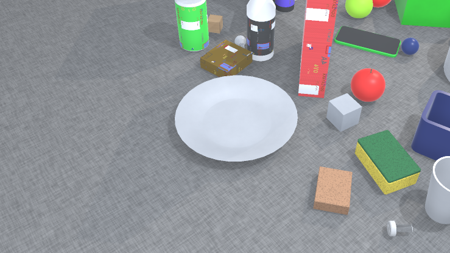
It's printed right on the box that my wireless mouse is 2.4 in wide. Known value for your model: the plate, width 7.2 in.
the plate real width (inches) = 7.2
